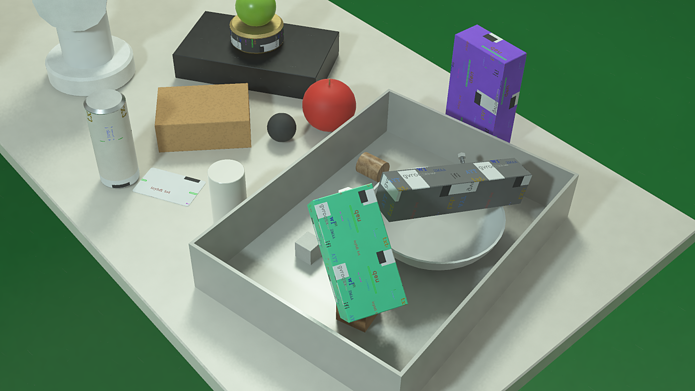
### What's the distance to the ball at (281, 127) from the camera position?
1216 mm

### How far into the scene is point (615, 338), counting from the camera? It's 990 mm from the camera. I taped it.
990 mm

